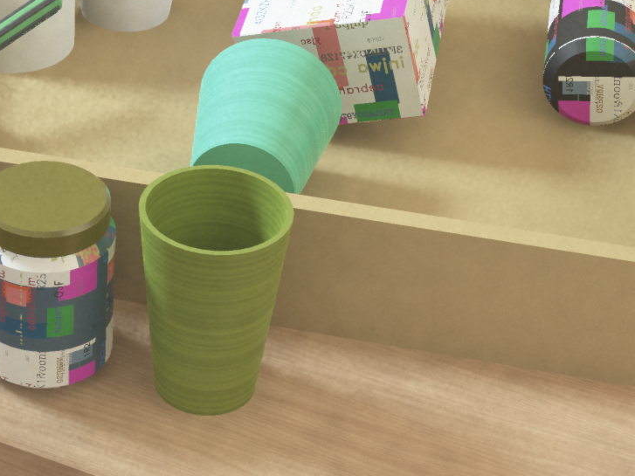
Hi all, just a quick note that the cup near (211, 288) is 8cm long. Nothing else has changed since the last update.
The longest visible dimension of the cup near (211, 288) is 8cm.
